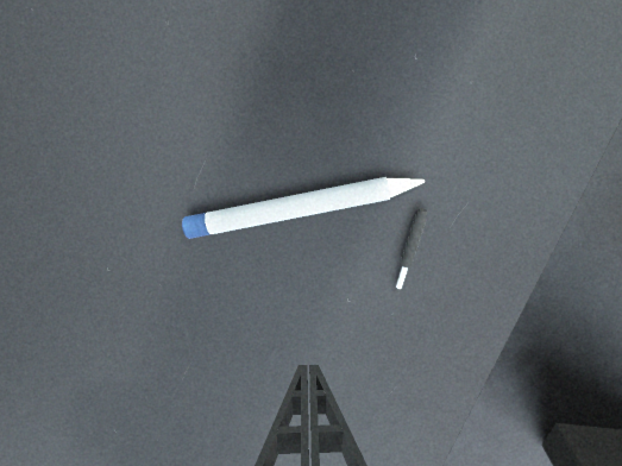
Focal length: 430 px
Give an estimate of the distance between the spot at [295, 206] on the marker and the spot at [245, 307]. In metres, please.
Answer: 0.09
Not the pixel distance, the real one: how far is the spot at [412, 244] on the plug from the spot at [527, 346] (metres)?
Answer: 1.122
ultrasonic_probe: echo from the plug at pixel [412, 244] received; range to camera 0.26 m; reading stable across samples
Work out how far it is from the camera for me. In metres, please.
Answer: 0.26
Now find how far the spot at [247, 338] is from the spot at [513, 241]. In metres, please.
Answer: 0.188
